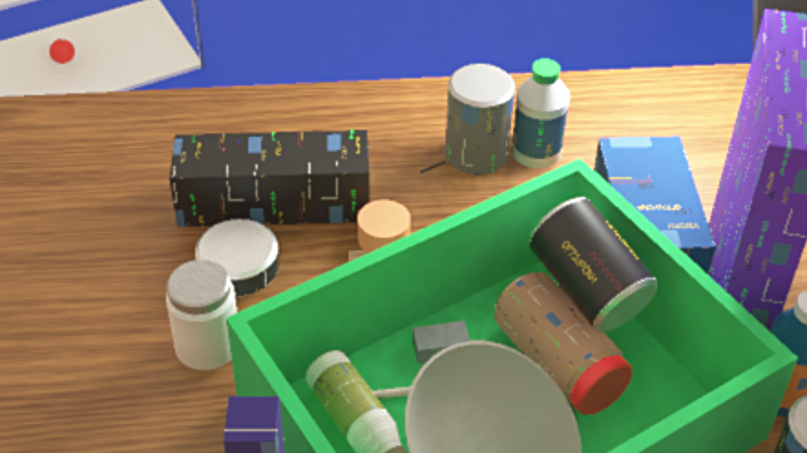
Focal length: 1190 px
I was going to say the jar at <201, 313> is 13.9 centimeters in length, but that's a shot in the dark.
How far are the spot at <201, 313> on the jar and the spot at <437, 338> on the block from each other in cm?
23
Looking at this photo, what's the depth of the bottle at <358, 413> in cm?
107.1
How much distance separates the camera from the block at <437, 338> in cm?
116.4
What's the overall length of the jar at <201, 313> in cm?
10.7
